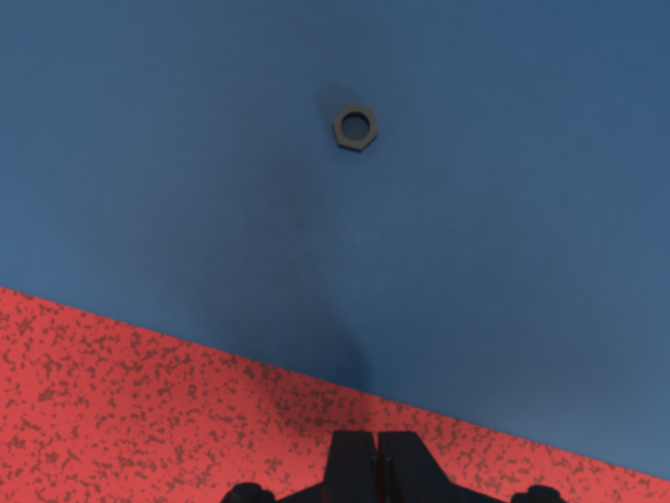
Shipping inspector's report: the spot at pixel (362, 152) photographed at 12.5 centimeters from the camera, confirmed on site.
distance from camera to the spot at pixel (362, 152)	12.5 centimeters
